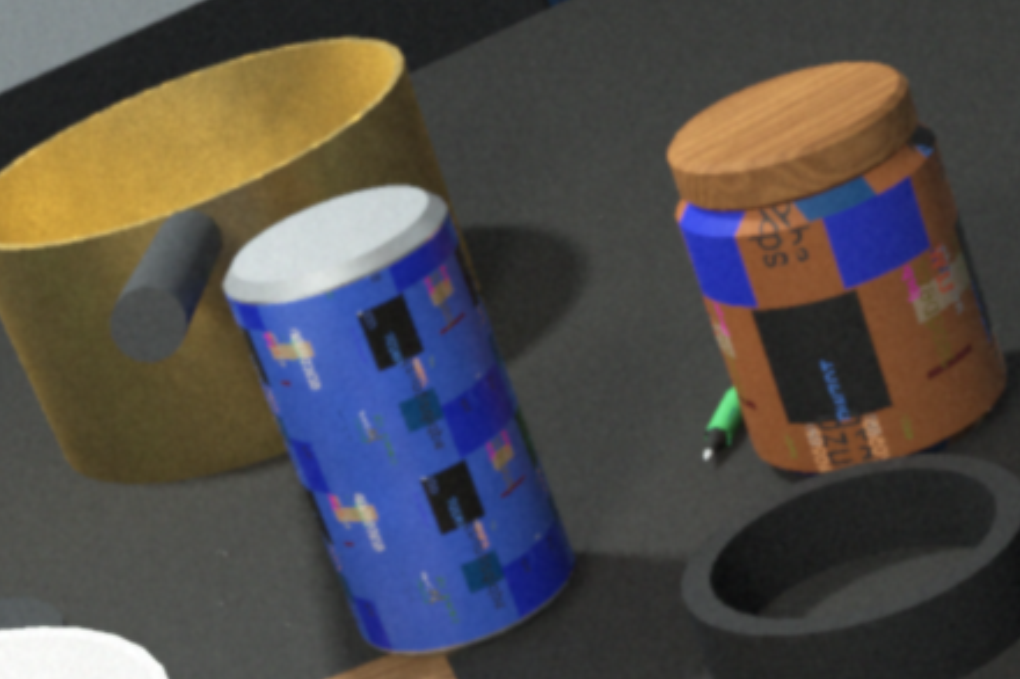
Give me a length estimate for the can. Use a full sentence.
The true length of the can, not its pixel size, is 13.2 cm.
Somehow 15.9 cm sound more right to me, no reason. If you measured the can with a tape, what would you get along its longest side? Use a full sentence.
The overall length of the can works out to 13.2 cm.
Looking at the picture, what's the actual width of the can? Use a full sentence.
The true width of the can is 6.4 cm.
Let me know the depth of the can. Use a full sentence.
Measured from the camera, the can is 85.5 cm away.
